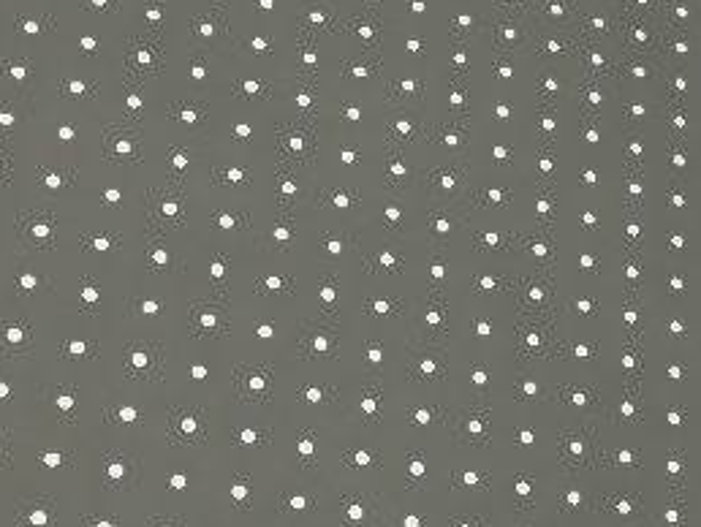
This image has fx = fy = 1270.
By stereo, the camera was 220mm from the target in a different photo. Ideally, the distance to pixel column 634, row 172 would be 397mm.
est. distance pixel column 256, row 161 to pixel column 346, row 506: 101mm
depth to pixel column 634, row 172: 392mm
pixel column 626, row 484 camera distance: 342mm
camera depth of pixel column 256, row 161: 361mm
